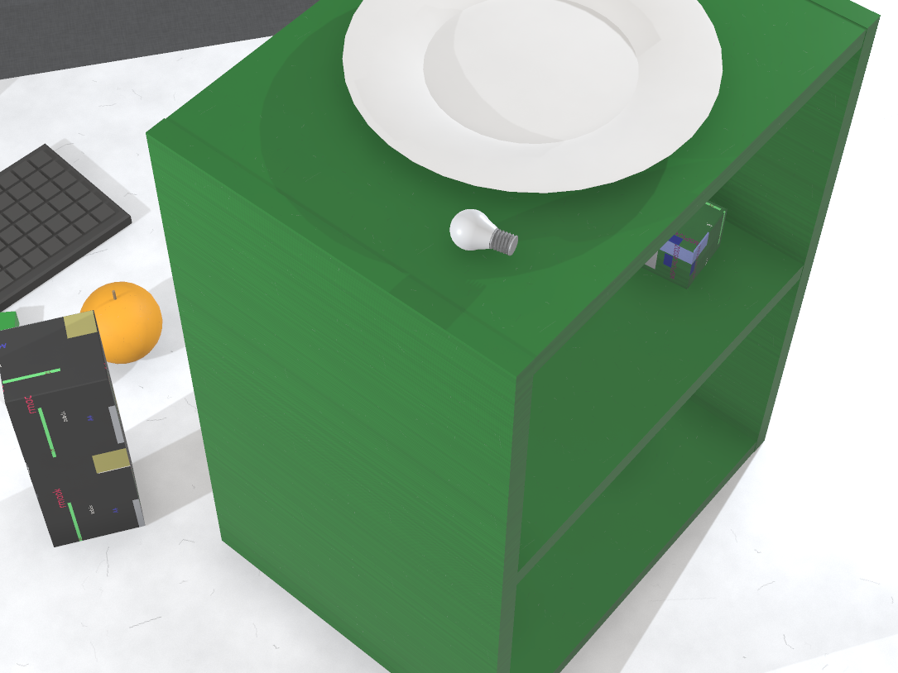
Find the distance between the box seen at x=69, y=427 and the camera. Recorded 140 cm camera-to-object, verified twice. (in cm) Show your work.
Distance from the camera = 140.0 cm (from the question)
Answer: 140.0 cm
